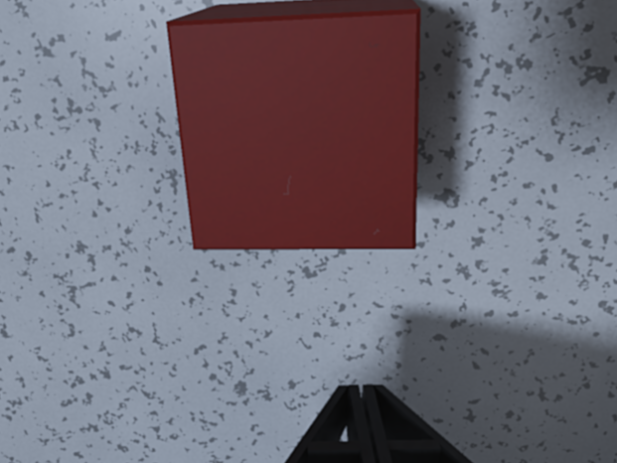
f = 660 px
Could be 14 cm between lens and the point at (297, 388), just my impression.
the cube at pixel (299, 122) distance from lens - 9.7 cm
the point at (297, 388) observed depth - 15.8 cm
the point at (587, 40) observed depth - 12.3 cm
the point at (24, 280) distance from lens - 15.3 cm
